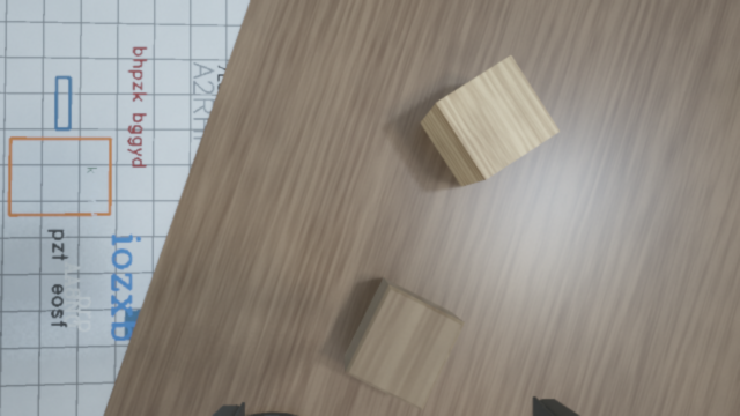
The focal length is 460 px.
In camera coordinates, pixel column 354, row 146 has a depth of 23.7 centimetres.
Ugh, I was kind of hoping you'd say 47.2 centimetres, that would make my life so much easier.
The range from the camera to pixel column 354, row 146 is 23.7 centimetres.
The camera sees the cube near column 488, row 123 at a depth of 20.1 centimetres.
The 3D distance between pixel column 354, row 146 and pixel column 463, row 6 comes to 9.5 centimetres.
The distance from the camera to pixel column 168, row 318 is 22.9 centimetres.
